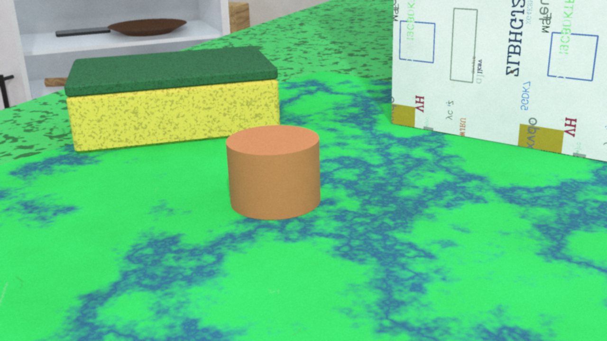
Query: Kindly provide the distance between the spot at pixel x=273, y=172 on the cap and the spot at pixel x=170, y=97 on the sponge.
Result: 4.5 inches.
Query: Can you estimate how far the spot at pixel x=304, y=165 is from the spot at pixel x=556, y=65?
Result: 5.4 inches.
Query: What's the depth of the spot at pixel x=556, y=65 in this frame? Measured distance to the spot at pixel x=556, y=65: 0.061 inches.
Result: I think there's been a mix-up: it looks like 12.2 inches, not 0.061 inches.
